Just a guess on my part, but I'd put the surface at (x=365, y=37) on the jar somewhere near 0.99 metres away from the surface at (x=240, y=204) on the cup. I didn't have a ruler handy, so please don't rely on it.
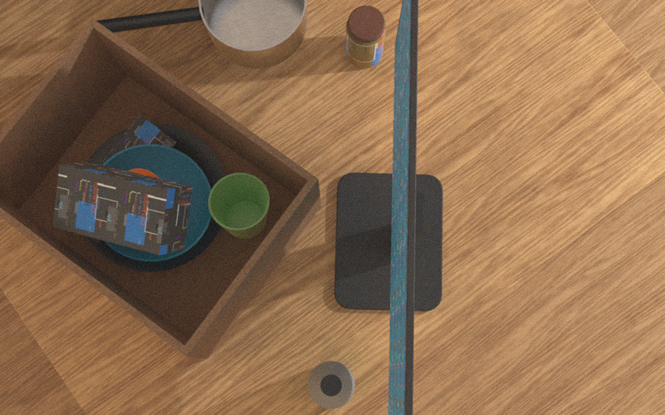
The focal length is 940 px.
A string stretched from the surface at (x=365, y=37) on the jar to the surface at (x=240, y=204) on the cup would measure 0.32 metres.
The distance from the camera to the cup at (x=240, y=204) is 1.47 metres.
